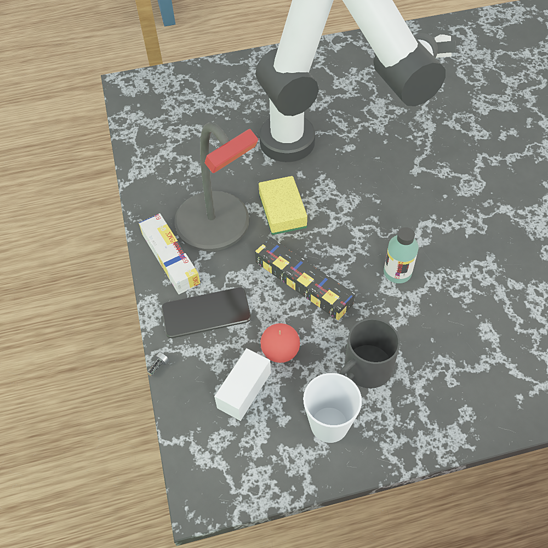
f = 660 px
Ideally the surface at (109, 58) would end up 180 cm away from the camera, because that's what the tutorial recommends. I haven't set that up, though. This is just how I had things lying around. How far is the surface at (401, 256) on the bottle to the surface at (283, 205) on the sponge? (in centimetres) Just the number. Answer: 27
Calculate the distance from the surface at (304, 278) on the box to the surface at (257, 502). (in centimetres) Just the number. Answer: 40
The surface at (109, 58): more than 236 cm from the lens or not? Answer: Yes
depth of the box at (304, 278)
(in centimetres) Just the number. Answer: 121
